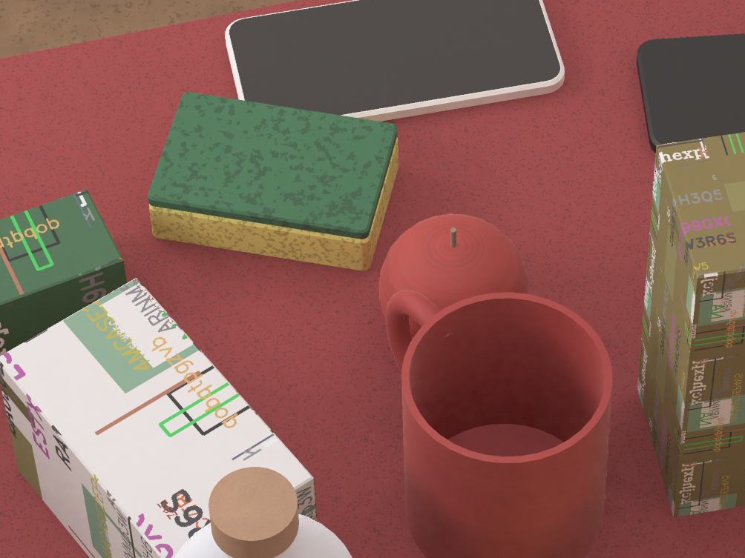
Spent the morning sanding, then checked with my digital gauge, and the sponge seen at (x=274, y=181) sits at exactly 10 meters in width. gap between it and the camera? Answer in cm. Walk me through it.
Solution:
10 meters can't be right, so I'll go by the picture.
True size: about 6.9 cm
Opposite edges: (261, 254), (284, 106)
Size in pixels = sqrt((284 - 261)^2 + (254 - 106)^2) = 150 px
Focal length: about 2980 px
Distance from the camera = focal length * true size / size in pixels = 2980 * 6.9 / 150 = 137.1 cm
